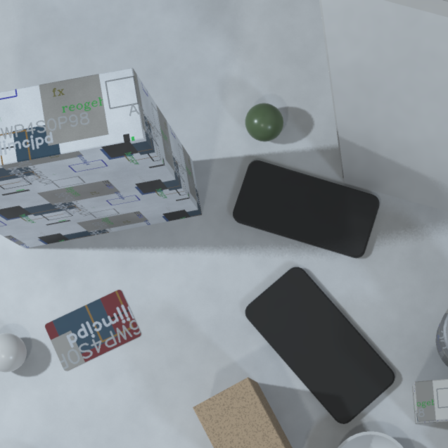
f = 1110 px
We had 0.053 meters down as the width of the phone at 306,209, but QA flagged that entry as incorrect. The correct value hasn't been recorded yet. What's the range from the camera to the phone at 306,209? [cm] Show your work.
Real size ≈ 6.9 cm
Edge pixels: (296, 240), (315, 177)
Apparent size = √((315 - 296)² + (240 - 177)²) = 66 px
Depth = focal length · real size / apparent size = 1110 · 6.9 / 66 = 116.0 cm
